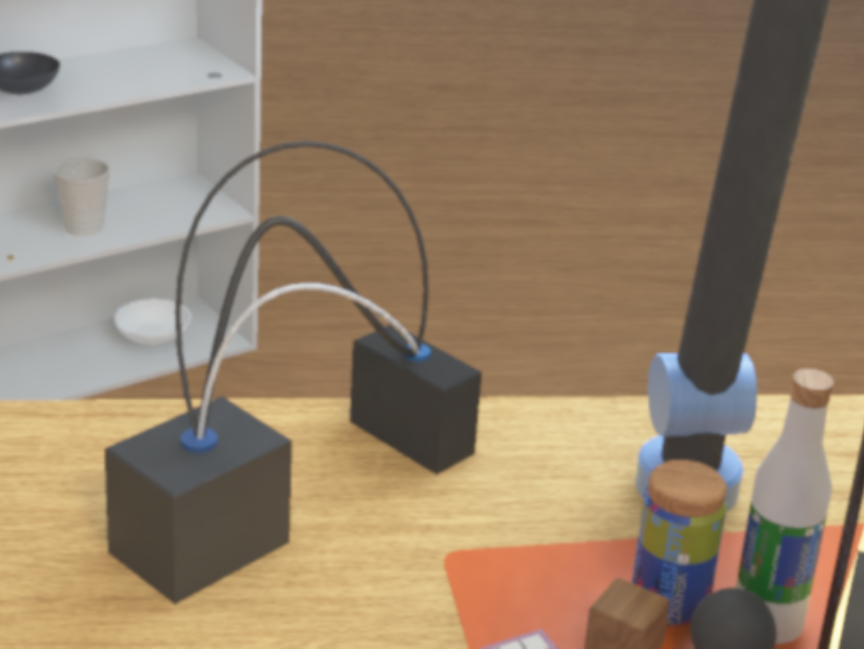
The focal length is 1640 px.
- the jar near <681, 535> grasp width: 0.06 metres
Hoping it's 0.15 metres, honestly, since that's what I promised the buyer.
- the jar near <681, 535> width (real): 0.06 metres
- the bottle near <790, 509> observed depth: 1.26 metres
